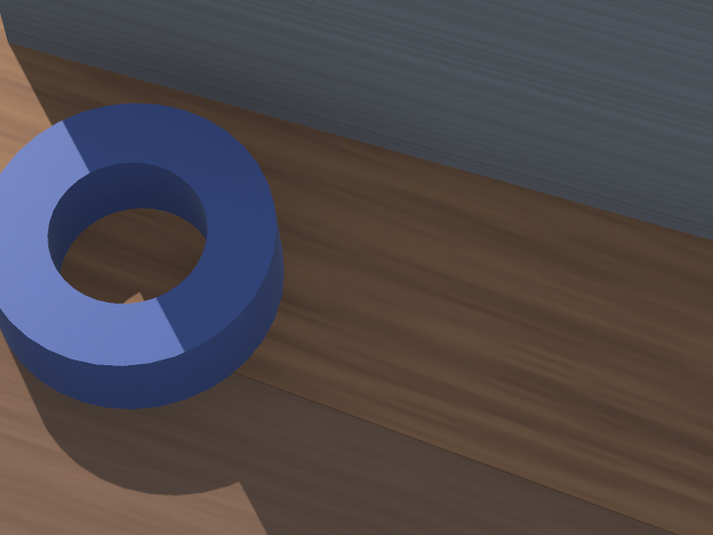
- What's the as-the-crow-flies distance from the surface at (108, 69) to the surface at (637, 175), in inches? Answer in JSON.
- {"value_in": 4.6}
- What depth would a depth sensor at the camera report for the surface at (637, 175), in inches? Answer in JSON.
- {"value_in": 37.2}
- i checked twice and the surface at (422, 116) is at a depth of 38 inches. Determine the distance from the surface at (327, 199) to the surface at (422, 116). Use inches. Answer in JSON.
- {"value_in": 1.1}
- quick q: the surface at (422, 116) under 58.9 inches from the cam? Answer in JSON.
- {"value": true}
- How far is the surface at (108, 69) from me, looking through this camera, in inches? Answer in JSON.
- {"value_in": 39.2}
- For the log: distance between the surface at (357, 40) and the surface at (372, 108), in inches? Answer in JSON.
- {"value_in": 1}
